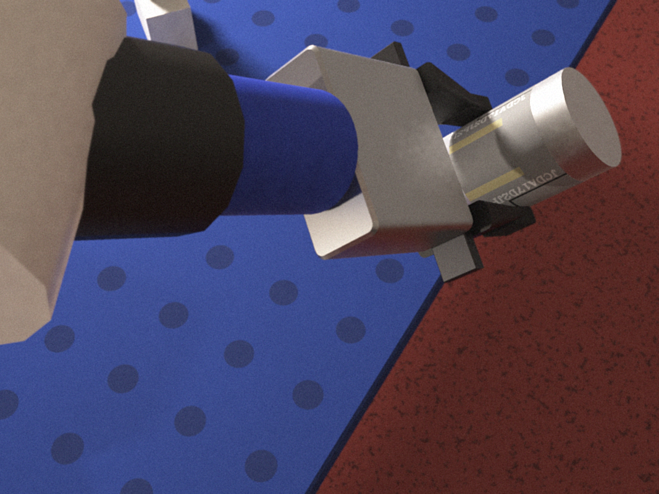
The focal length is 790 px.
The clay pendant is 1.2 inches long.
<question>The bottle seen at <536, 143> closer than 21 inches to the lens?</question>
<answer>yep</answer>
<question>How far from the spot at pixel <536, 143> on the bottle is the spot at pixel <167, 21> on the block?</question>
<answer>Somewhere around 15 inches.</answer>
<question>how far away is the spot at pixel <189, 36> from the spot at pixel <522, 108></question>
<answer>I get 15 inches.</answer>
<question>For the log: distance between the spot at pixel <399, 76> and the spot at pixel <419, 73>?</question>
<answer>The distance is about 1 inch.</answer>
